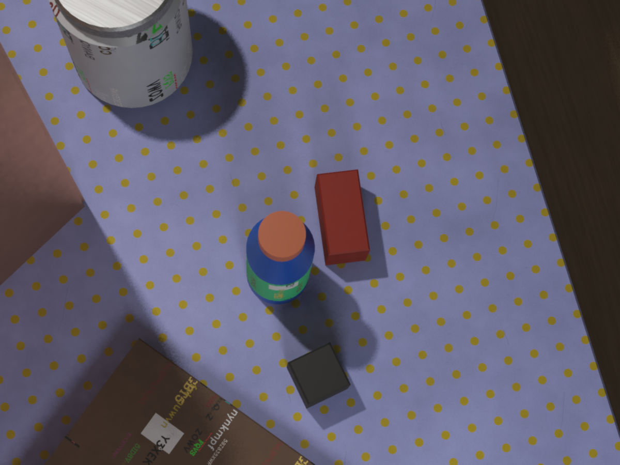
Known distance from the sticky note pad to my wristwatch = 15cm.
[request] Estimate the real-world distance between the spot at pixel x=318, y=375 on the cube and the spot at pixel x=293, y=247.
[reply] The straight-line distance between the spot at pixel x=318, y=375 on the cube and the spot at pixel x=293, y=247 is 12.2cm.
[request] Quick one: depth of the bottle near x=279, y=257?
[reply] The depth of the bottle near x=279, y=257 is 76.2cm.
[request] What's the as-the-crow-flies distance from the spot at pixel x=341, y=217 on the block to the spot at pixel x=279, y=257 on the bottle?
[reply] The vector from the spot at pixel x=341, y=217 on the block to the spot at pixel x=279, y=257 on the bottle has a length of 11.4cm.
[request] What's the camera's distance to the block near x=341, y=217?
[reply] The block near x=341, y=217 is at a depth of 86.5cm.
